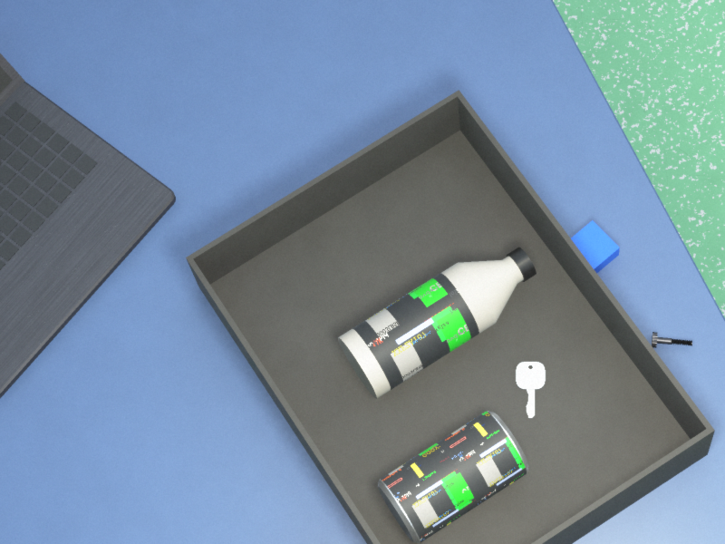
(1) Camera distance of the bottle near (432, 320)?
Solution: 1.72 meters
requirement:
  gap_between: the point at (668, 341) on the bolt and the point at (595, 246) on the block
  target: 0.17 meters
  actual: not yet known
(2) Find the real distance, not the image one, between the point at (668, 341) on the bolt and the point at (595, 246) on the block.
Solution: 0.11 meters
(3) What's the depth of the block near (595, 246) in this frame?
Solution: 1.79 meters
